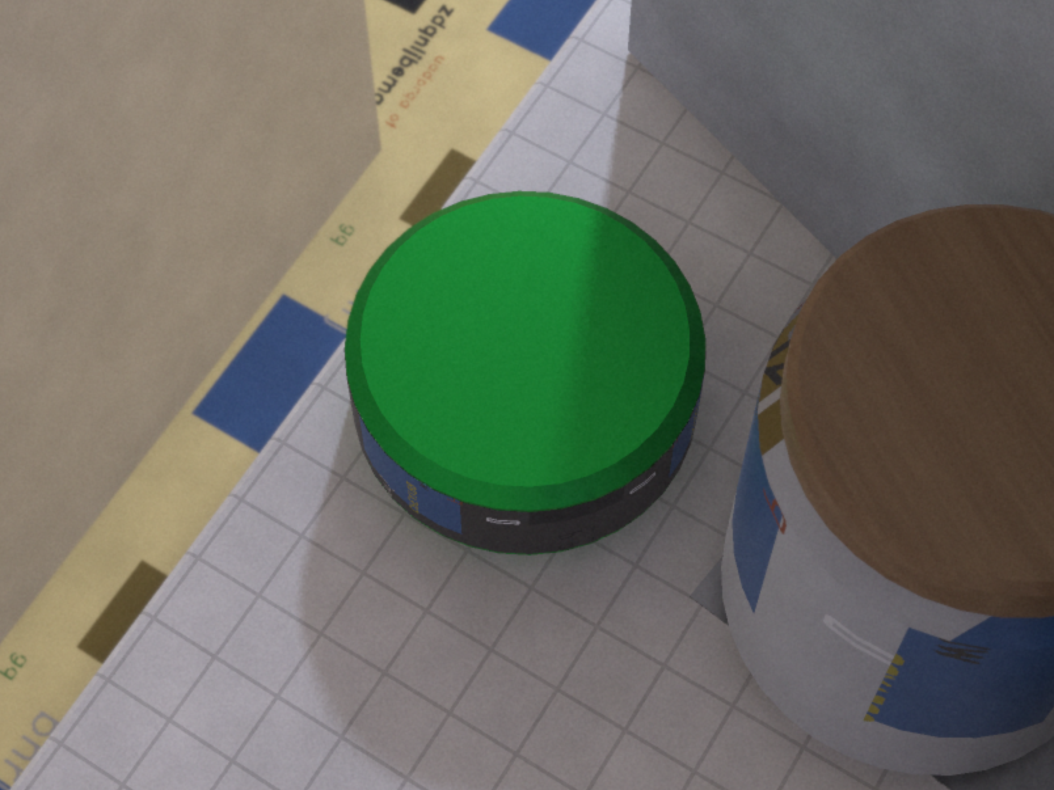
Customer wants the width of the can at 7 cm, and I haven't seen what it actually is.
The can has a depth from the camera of 46 cm.
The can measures 8 cm across.
